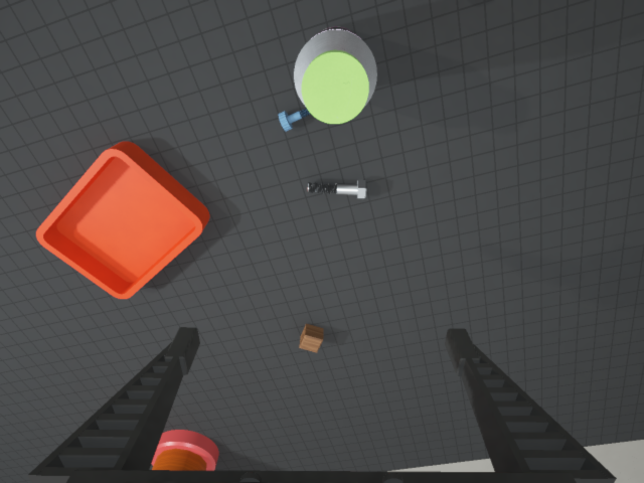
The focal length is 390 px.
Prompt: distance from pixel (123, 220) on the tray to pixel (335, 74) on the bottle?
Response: 0.275 m

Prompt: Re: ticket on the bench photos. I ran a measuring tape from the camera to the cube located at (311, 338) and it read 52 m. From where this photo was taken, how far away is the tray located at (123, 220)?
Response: 0.36 m

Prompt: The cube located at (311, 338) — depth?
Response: Roughly 0.402 m. The 52 m figure must have the wrong number or unit.

